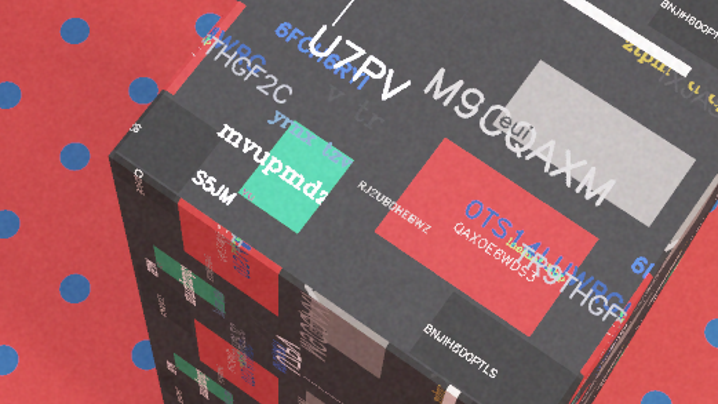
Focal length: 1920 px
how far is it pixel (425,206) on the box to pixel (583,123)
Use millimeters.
26
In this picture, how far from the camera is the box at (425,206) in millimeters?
271
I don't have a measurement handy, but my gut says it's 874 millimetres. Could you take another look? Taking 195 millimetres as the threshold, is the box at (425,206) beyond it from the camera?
yes
